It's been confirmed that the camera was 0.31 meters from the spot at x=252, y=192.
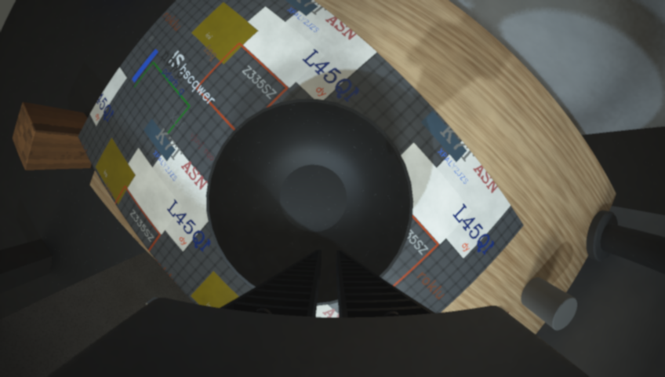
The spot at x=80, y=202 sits 1.06 meters from the camera.
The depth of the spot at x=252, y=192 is 0.31 meters.
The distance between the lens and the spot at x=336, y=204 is 0.33 meters.
